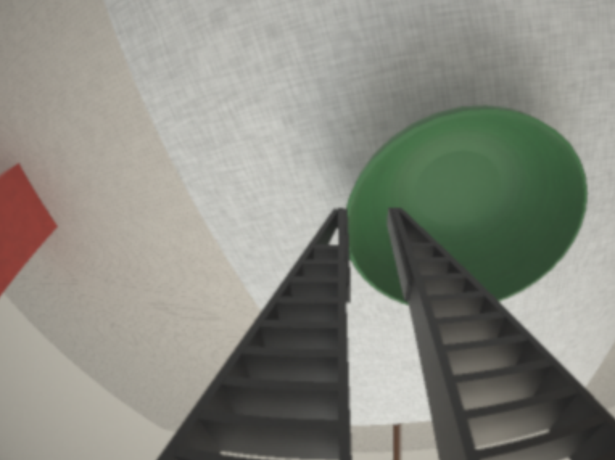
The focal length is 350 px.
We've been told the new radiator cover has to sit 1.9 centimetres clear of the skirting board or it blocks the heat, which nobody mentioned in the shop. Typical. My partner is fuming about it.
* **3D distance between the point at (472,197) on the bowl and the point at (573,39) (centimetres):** 15.2
